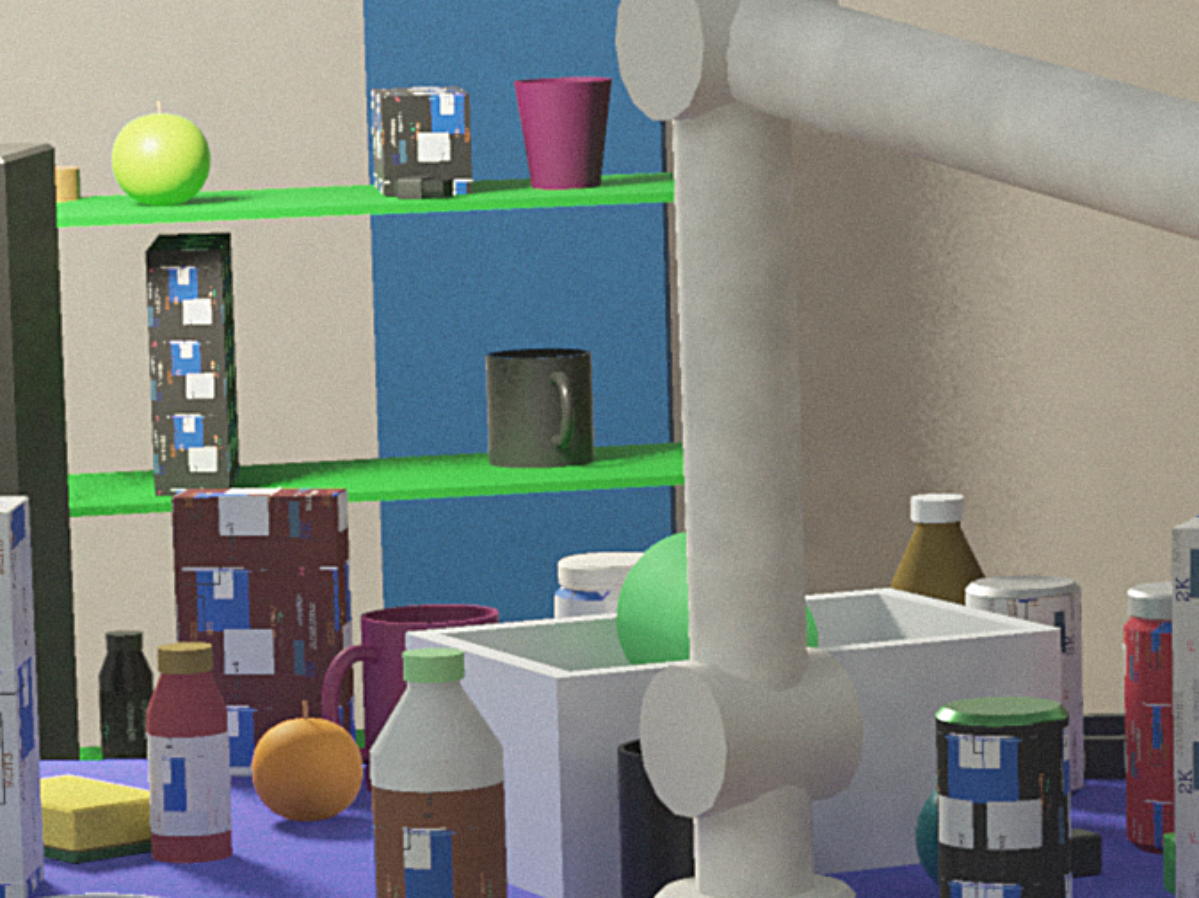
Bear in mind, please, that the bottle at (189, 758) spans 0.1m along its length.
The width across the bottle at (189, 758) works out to 0.04m.
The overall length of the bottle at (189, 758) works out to 0.1m.
